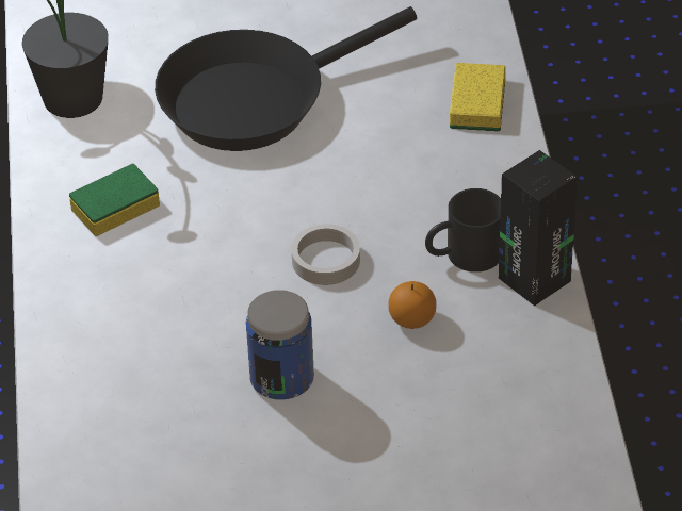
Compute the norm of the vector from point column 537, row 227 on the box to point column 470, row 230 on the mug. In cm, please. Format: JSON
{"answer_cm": 13}
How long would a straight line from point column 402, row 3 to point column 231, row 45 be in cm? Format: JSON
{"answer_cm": 28}
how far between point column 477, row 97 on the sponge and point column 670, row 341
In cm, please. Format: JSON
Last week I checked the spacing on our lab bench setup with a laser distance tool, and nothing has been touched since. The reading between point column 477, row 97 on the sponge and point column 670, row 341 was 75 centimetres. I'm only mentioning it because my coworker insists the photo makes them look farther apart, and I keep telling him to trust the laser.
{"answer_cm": 75}
